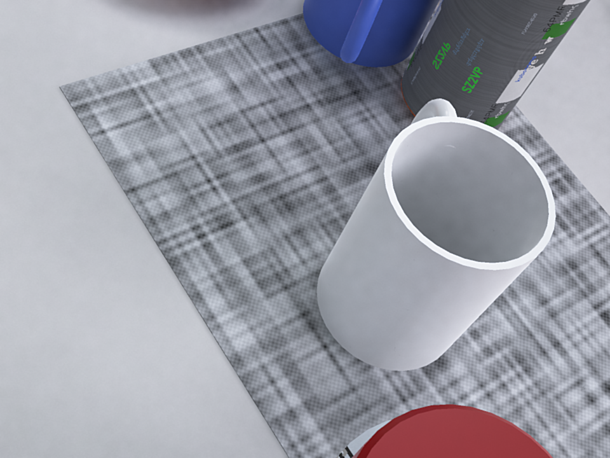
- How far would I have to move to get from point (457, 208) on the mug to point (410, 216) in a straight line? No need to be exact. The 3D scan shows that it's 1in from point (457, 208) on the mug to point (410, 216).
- 1in.
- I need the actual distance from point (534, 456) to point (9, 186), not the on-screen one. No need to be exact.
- 11in.
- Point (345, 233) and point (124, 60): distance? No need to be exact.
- 7in.
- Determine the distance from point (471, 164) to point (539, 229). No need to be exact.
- 2in.
